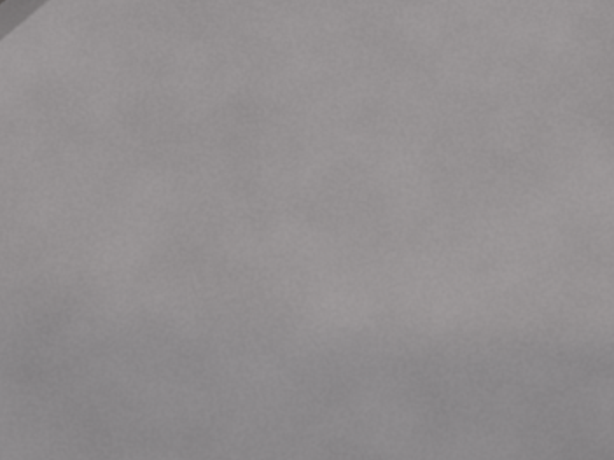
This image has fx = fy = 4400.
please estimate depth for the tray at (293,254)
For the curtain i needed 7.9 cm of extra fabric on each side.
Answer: 94.3 cm.
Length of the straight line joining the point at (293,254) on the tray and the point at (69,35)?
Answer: 7.3 cm.
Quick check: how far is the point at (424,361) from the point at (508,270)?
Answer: 2.8 cm.
